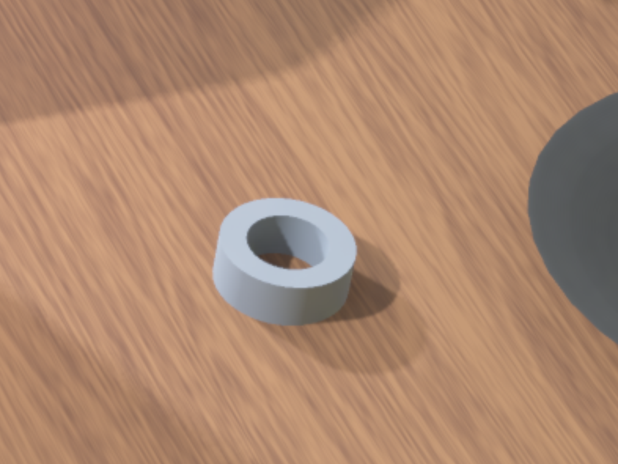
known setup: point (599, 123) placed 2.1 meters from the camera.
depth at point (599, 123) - 2.1 meters
